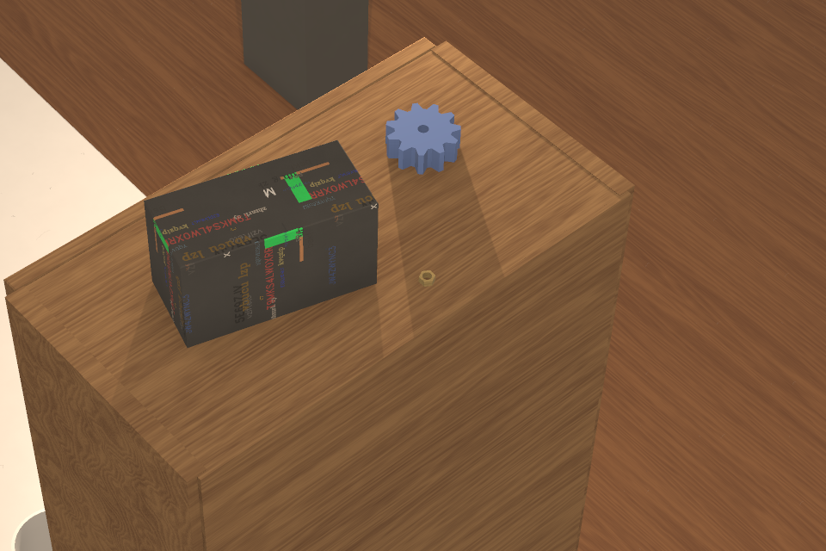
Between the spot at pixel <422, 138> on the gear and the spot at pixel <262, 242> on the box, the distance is 19 cm.
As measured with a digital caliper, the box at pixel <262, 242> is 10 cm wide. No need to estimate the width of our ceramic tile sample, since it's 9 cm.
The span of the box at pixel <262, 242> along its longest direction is 16 cm.
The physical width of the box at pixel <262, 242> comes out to 10 cm.
